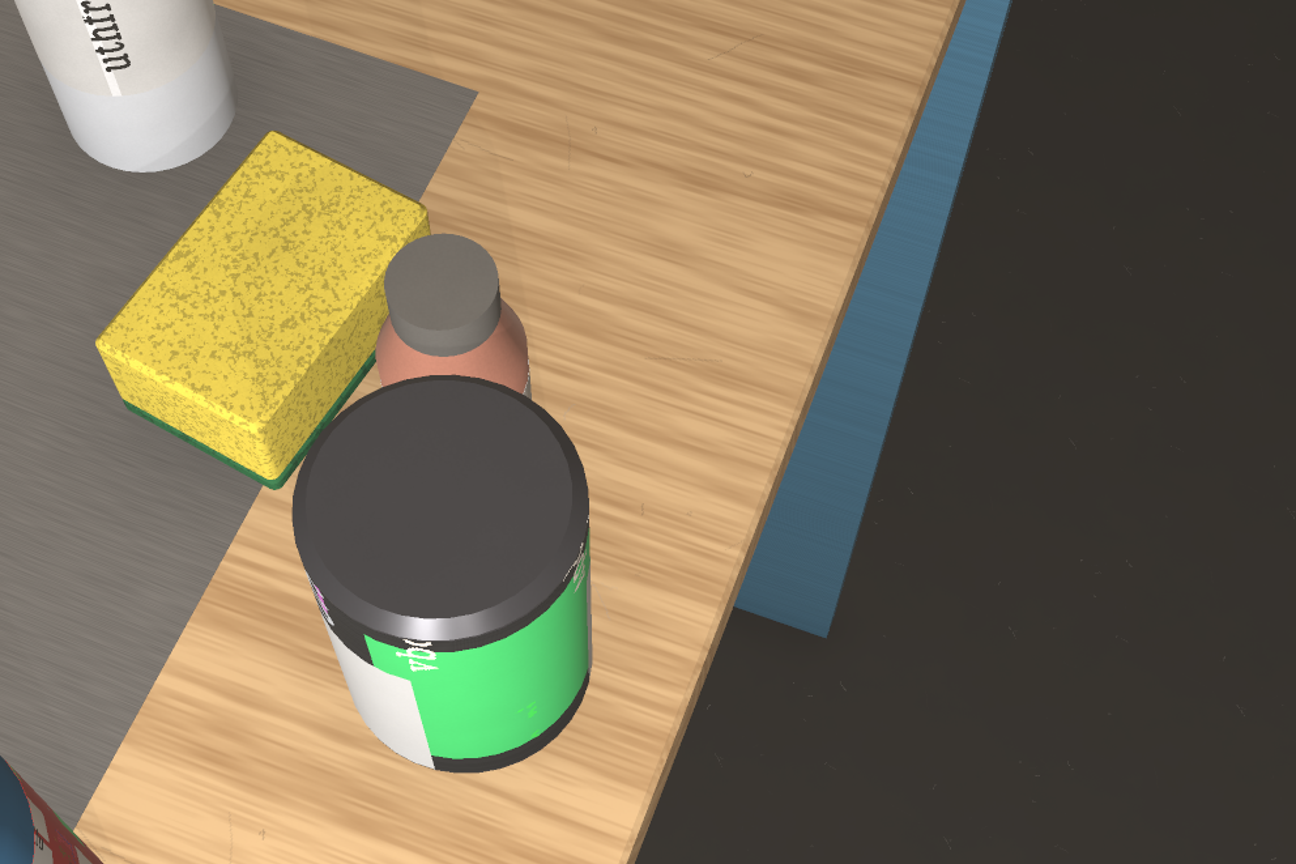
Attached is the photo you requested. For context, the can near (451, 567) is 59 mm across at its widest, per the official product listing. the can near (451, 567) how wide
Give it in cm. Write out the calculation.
Physical span = 5.9 cm (your figure)
There's nothing to calculate: the width is 5.9 cm.
